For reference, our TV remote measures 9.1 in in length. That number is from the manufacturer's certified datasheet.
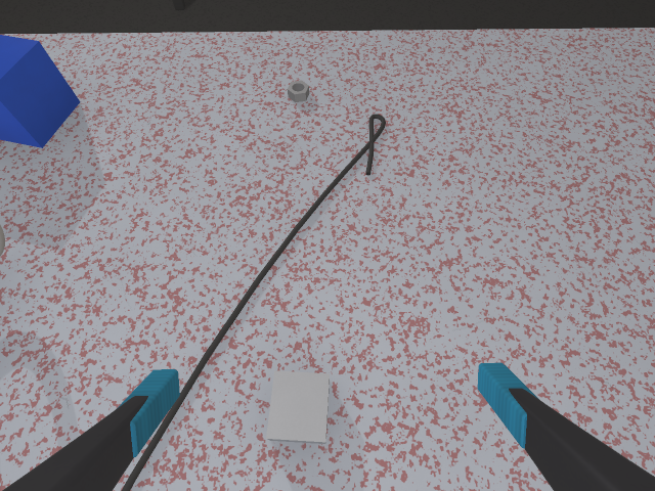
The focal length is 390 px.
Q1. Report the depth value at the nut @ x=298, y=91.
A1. 12.6 in.

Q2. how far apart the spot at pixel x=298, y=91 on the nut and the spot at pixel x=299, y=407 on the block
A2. 9.6 in.

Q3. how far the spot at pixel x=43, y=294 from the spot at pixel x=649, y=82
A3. 19.7 in.

